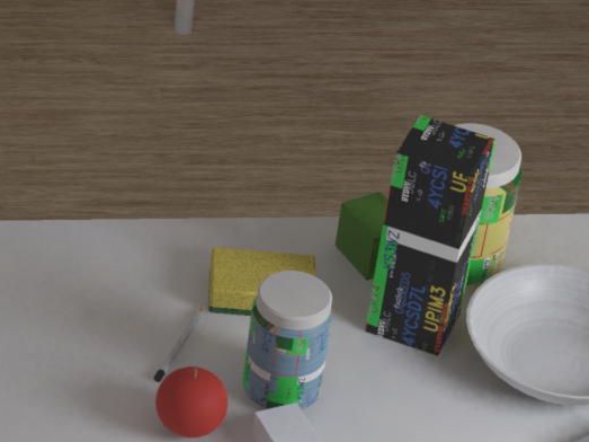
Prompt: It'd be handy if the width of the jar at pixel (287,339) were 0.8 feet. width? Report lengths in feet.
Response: approximately 0.2 feet

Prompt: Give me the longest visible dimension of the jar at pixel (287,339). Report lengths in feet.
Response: approximately 0.4 feet

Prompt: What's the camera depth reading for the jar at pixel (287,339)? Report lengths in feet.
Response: approximately 7.1 feet

